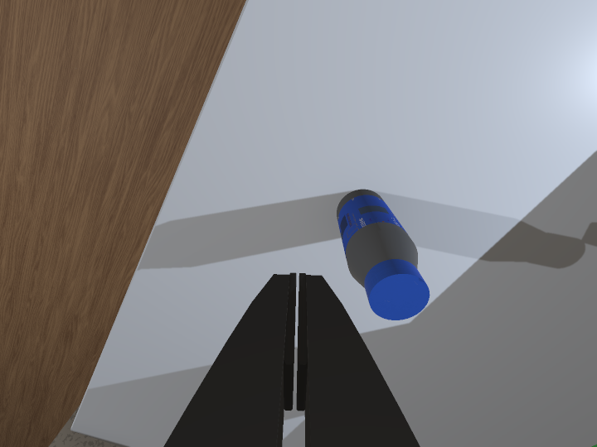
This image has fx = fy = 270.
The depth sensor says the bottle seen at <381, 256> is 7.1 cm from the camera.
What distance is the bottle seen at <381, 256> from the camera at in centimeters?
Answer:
7.1
